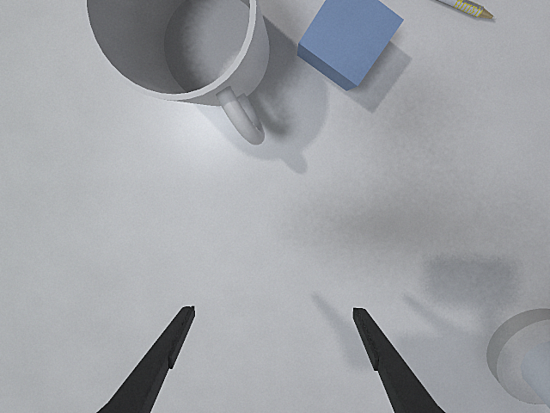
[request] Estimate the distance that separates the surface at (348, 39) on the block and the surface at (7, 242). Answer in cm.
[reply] 34.4 centimetres
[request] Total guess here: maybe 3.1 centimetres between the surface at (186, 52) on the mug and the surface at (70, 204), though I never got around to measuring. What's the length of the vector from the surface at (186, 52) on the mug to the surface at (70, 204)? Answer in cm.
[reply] 16.9 centimetres
